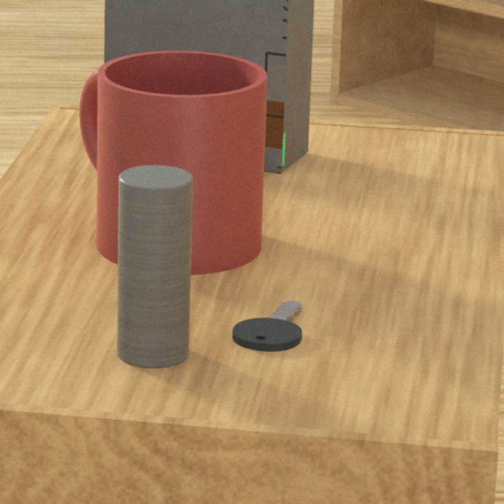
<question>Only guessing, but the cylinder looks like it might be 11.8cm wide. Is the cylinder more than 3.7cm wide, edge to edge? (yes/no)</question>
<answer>no</answer>
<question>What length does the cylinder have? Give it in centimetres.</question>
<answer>It comes to about 7.5cm.</answer>
